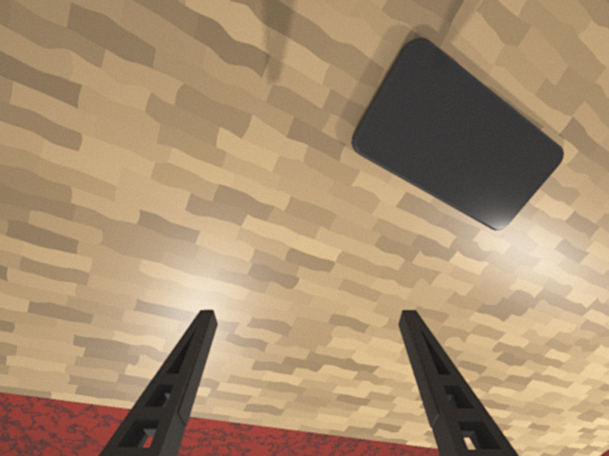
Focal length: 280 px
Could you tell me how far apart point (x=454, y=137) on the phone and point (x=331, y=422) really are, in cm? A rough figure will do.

approximately 32 cm

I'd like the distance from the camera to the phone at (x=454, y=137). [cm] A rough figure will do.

approximately 19 cm

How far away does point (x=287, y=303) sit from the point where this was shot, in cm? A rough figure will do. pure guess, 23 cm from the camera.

approximately 24 cm

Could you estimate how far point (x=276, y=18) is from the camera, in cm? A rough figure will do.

approximately 15 cm

